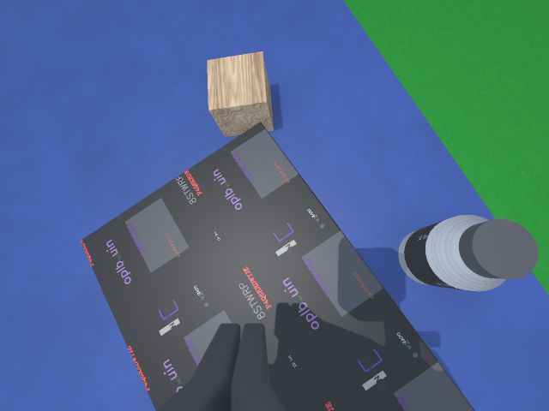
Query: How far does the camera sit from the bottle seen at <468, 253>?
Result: About 144 millimetres.
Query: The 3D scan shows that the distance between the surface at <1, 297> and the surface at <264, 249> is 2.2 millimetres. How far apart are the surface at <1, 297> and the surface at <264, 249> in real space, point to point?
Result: That 2.2 millimetres doesn't fit this picture. I'd estimate 289 millimetres.
